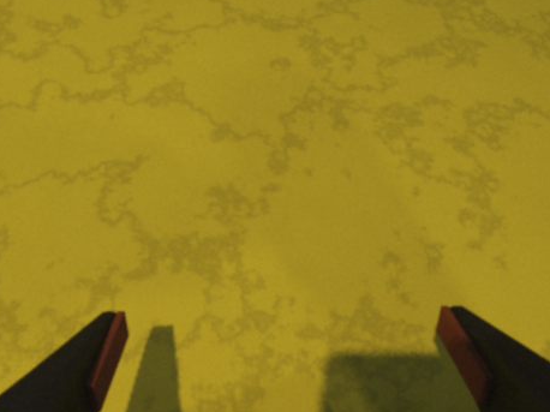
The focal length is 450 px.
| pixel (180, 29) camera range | 11 inches. |
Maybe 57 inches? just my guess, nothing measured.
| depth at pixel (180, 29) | 11 inches. |
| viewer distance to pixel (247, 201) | 9 inches. |
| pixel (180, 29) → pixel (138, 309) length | 7 inches. |
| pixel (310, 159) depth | 9 inches. |
